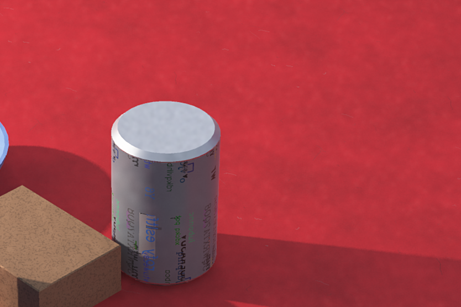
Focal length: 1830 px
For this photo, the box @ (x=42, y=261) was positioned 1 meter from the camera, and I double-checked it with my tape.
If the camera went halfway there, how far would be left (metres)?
0.5 meters.

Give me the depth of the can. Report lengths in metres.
Approx. 1 meter.

